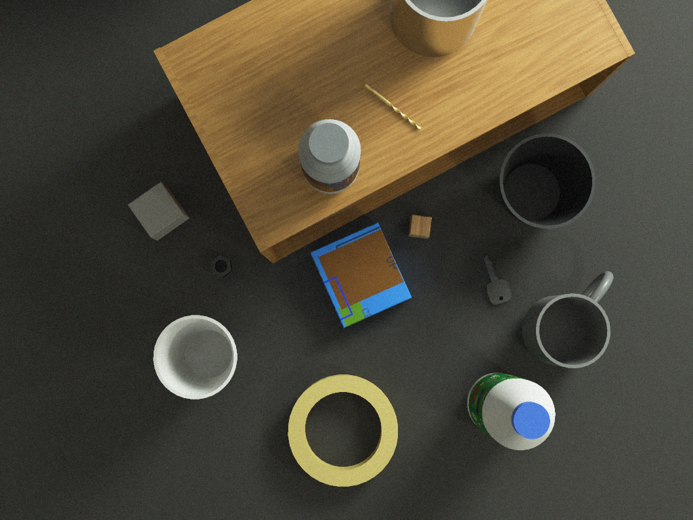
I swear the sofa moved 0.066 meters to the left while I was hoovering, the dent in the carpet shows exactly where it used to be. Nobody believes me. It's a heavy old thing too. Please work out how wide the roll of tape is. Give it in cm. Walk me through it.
Distance ≈ 104.5 cm
Endpoints: (288, 430), (397, 430)
Size in pixels = 397 - 288 = 109 px
Focal length ≈ 1070 px
Physical size = distance × size in pixels / focal length = 104.5 × 109 / 1070 = 10.6 cm
